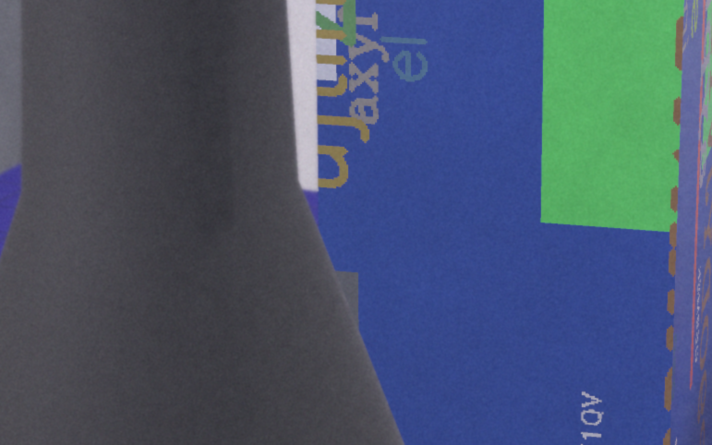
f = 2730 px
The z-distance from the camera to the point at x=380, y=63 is 425 mm.
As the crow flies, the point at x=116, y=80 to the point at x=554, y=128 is 138 mm.
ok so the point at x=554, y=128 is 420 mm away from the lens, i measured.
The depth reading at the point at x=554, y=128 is 420 mm.
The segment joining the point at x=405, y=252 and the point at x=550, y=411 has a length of 34 mm.
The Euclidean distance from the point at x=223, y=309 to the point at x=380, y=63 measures 129 mm.
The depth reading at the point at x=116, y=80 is 294 mm.
